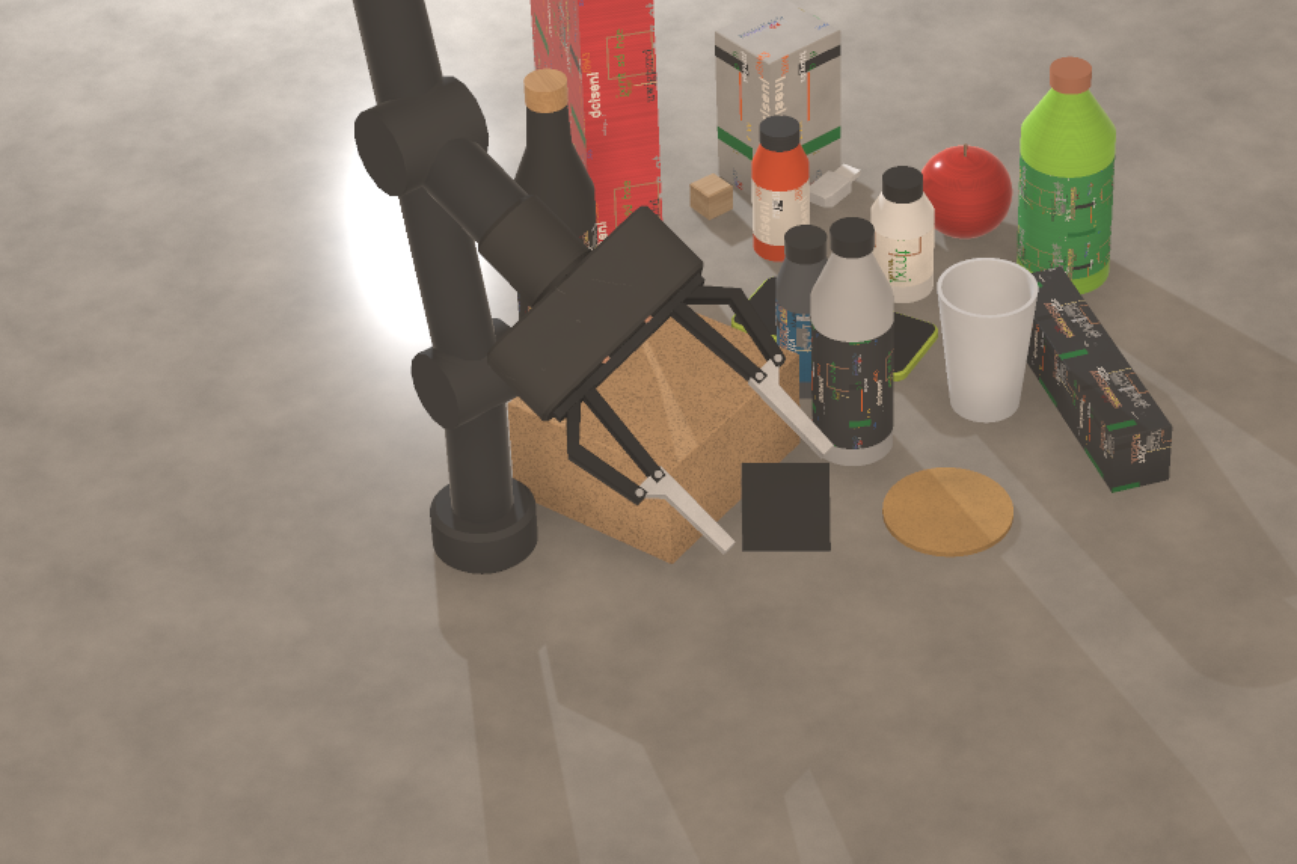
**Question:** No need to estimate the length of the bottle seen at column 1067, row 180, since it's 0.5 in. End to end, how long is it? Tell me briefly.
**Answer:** About 0.5 ft, going by the photo. Is 0.5 in a typo?

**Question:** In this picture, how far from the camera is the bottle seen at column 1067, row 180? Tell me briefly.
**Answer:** The bottle seen at column 1067, row 180 sits about 7.8 ft away.

